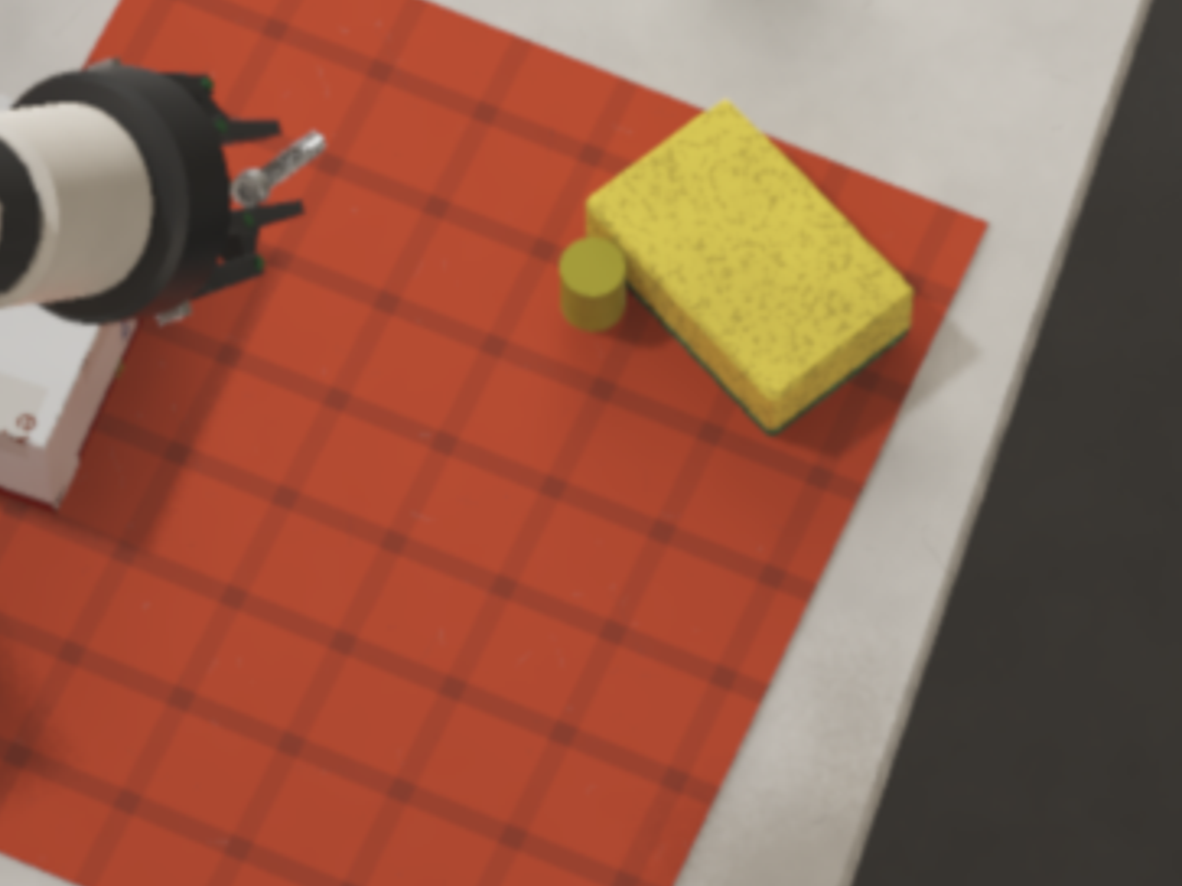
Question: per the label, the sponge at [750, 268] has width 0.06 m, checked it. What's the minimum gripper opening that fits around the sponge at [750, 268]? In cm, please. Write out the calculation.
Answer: Physical size ≈ 6.0 cm, as given
There's nothing to calculate: the width is 6.0 cm.
